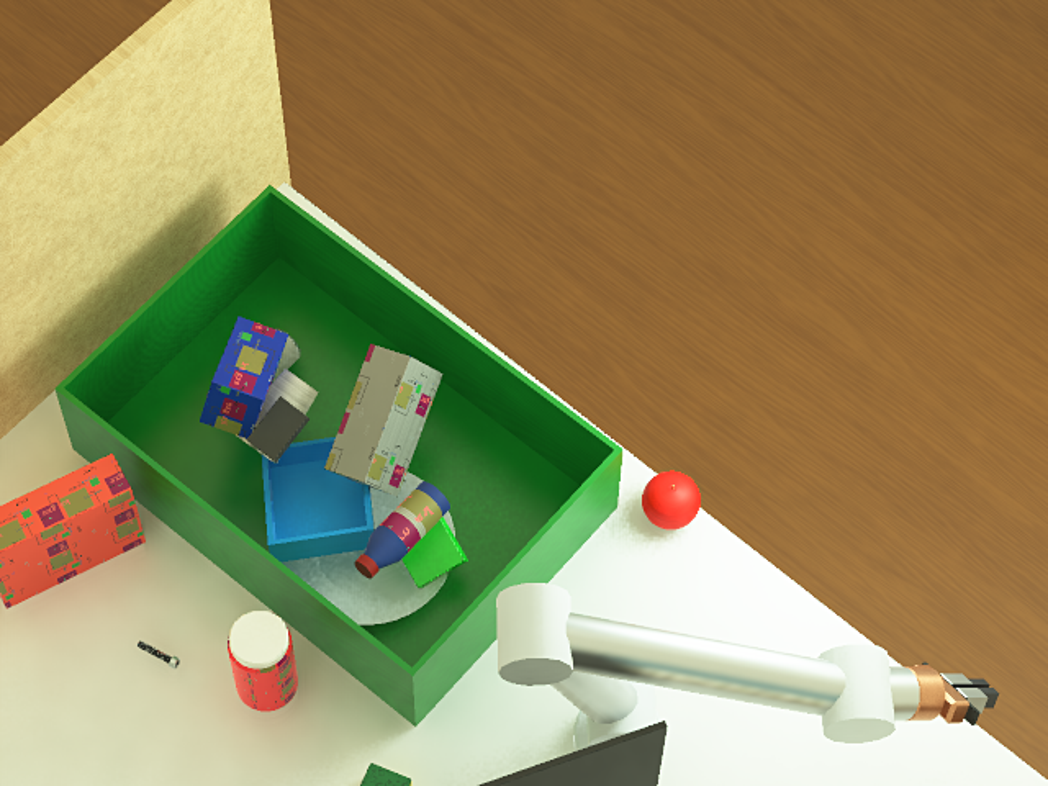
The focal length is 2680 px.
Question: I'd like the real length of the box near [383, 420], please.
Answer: 0.17 m

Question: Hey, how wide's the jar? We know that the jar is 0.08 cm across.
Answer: 0.08 cm can't be right. It looks like about 0.08 m.

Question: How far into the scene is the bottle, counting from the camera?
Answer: 3.34 m

